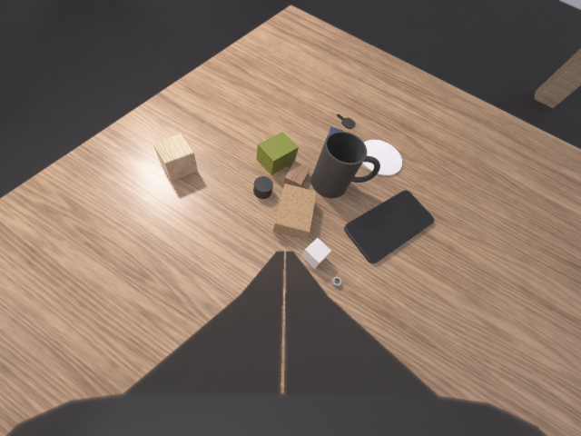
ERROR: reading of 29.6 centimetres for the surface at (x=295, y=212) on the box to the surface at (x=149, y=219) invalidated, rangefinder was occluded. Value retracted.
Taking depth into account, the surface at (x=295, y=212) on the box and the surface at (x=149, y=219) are 21.9 centimetres apart.
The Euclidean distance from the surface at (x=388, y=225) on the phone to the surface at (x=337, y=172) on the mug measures 13.2 centimetres.
